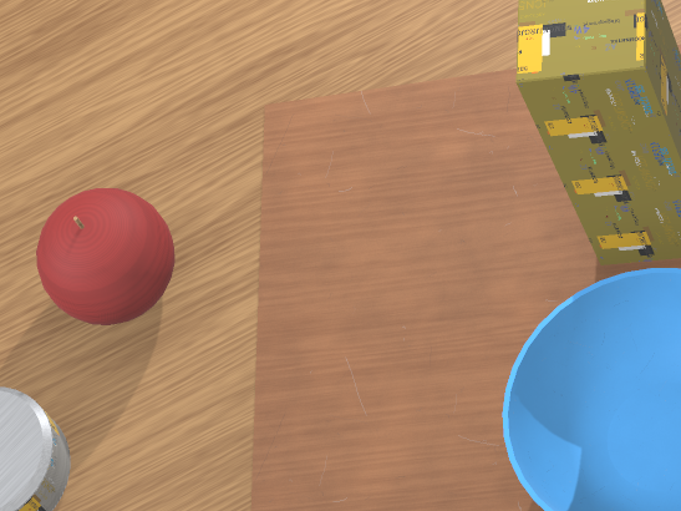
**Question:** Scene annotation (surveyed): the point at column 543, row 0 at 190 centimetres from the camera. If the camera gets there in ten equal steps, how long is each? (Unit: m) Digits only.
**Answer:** 0.19

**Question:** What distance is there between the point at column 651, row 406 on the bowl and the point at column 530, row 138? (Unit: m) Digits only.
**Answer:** 0.26

